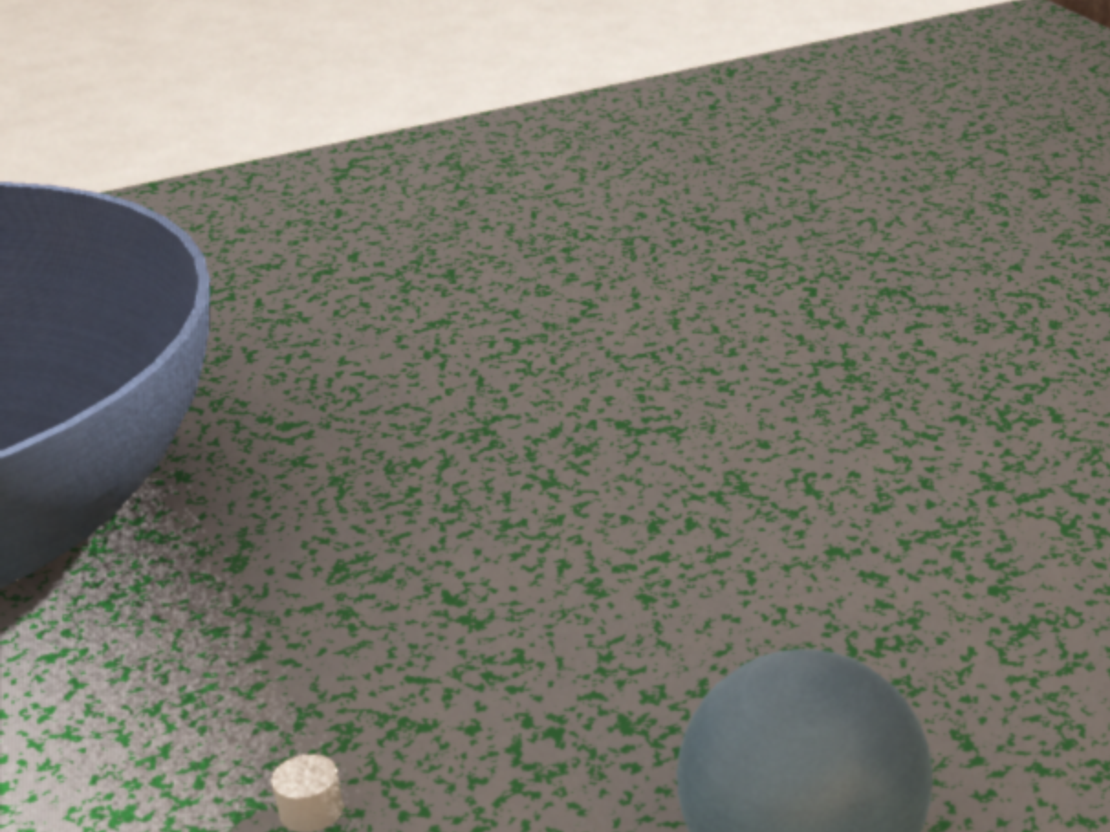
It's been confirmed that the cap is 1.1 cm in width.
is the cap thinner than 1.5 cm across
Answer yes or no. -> Yes.
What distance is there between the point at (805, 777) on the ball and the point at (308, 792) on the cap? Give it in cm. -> I get 9.8 cm.
